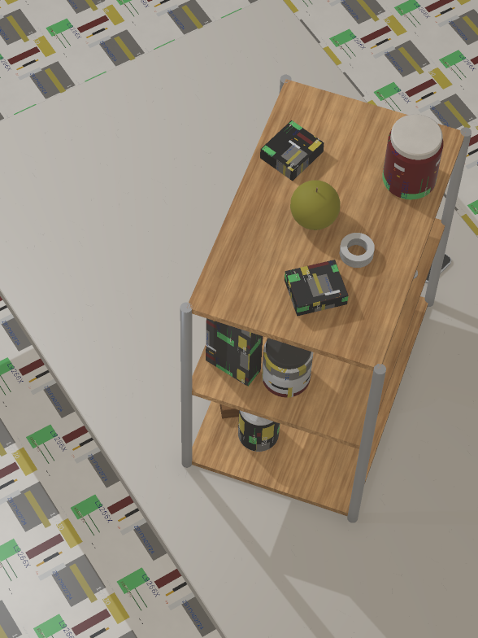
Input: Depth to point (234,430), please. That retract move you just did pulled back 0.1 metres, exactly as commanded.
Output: 3.3 metres
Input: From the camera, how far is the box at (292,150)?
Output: 2.9 metres
